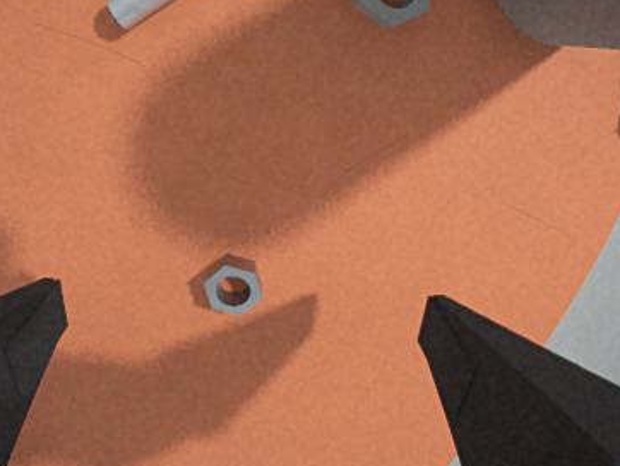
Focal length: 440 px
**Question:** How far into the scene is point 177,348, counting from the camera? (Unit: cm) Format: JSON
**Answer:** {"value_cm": 15}

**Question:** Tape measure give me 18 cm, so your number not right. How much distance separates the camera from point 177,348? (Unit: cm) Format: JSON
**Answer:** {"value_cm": 18}

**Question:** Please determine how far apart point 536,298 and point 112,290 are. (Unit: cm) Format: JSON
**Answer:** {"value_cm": 18.9}

